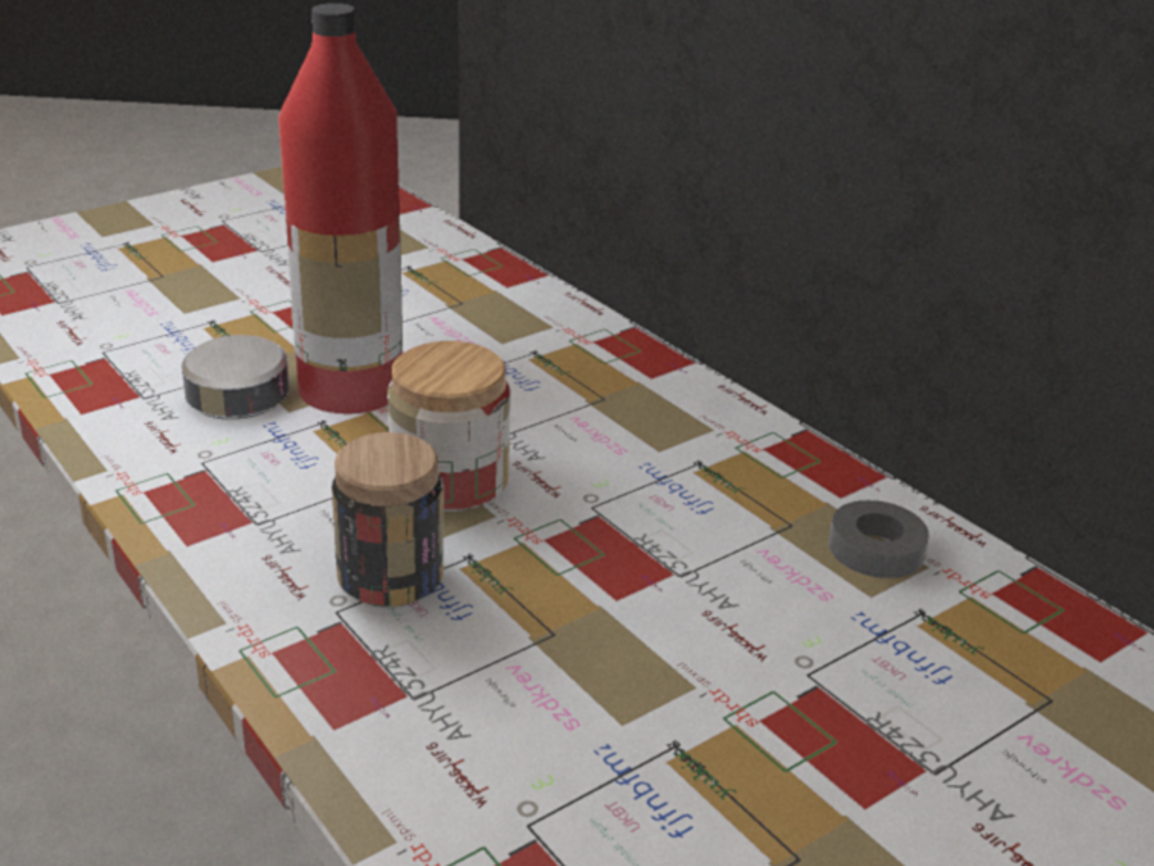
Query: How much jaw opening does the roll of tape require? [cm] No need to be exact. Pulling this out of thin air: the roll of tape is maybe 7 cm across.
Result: about 6 cm
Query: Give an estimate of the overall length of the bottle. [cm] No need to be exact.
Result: about 32 cm
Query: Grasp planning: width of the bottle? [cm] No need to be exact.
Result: about 8 cm
